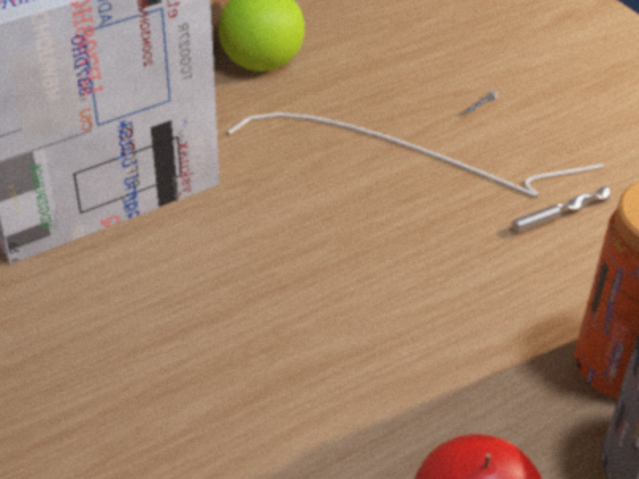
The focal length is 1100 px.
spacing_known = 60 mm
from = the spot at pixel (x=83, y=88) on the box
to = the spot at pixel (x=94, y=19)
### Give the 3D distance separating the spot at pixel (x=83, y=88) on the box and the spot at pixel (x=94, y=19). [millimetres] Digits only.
60

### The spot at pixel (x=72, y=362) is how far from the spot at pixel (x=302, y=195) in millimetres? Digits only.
265

